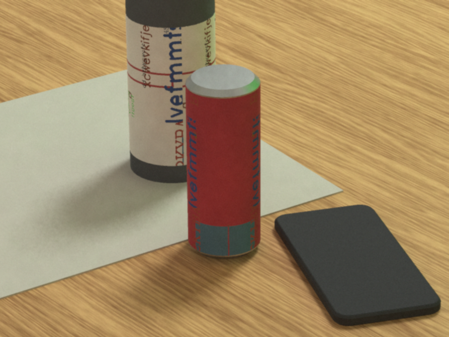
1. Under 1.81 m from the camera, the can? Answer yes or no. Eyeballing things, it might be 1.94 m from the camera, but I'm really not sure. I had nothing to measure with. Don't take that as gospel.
Yes.
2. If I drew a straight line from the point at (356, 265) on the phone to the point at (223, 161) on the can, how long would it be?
0.12 m.
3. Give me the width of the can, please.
0.05 m.
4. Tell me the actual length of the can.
0.14 m.
